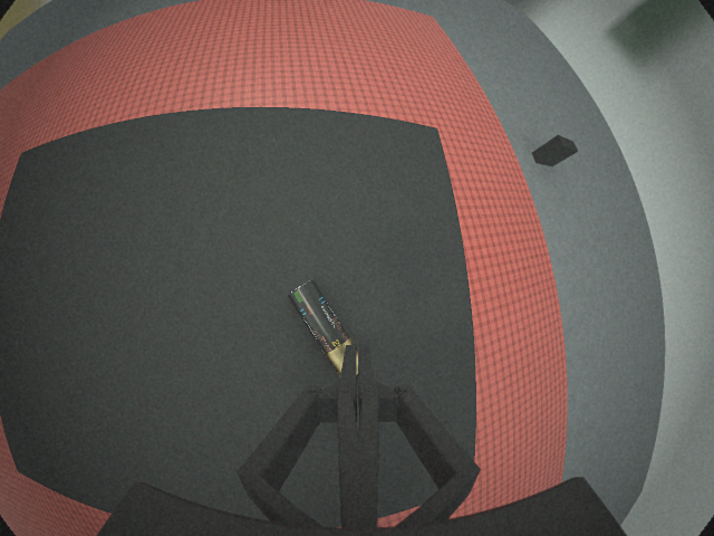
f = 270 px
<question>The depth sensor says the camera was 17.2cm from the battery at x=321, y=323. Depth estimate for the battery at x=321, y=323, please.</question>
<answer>17.2cm</answer>
